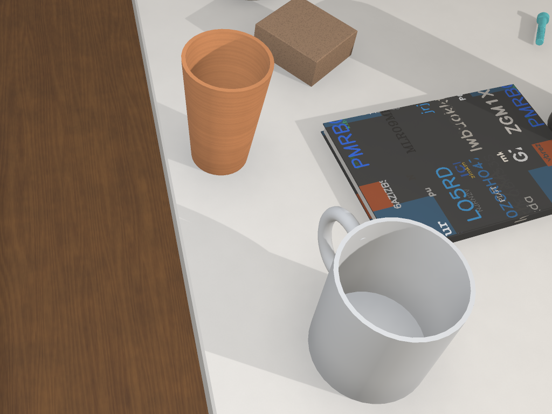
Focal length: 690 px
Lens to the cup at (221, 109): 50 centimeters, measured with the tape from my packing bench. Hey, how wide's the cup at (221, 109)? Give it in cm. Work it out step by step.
Depth = 50.0 cm (your figure)
Endpoints: (186, 105), (265, 97)
Apparent size = √((265 − 186)² + (105 − 97)²) = 79 px
Real size = depth × apparent size ÷ focal length = 50.0 × 79 ÷ 690 = 5.7 cm
